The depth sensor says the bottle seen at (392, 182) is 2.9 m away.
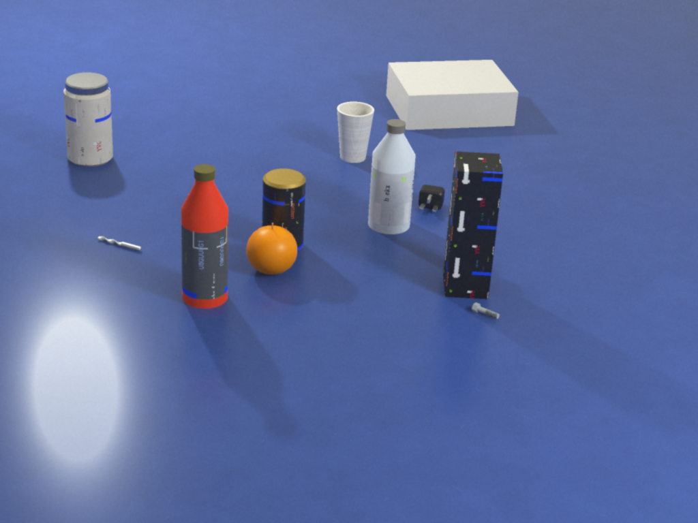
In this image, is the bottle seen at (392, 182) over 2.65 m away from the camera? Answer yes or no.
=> Yes.
